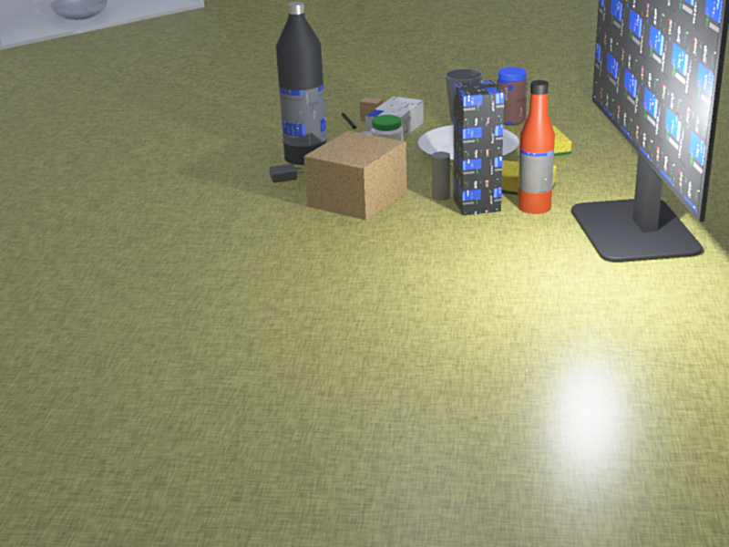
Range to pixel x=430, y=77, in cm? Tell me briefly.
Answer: Maybe 261.5 cm.
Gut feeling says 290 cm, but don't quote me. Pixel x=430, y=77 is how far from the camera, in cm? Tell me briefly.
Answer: Its depth is about 261.5 cm.
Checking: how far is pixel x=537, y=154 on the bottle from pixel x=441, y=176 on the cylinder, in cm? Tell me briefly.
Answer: Roughly 18.7 cm.
